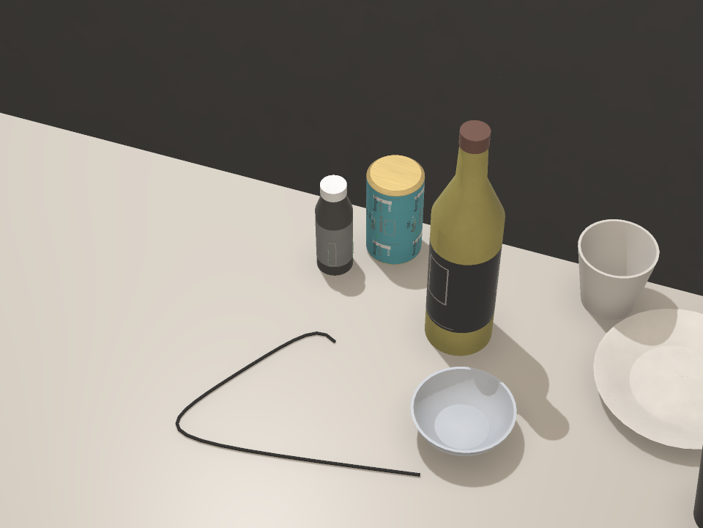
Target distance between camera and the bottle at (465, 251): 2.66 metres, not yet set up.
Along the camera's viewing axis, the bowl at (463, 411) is 1.44 metres out.
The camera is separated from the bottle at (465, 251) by 1.36 metres.
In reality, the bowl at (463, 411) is 0.11 metres wide.
